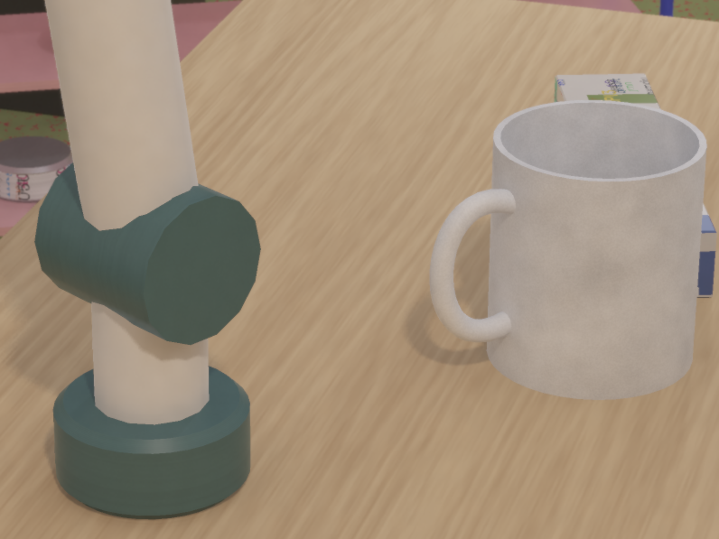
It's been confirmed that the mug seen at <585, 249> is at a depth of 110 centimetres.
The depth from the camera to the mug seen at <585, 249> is 110 centimetres.
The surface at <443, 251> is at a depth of 110.3 centimetres.
